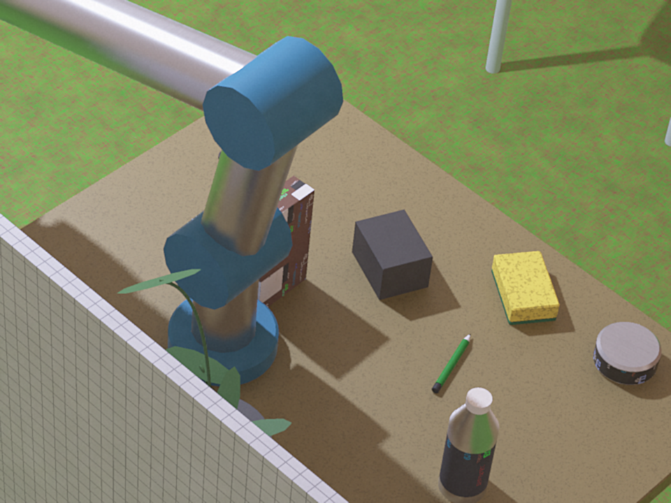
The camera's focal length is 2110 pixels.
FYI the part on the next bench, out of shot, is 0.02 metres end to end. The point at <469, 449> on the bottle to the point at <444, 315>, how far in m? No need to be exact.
0.3

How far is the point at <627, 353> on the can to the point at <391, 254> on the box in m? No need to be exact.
0.3

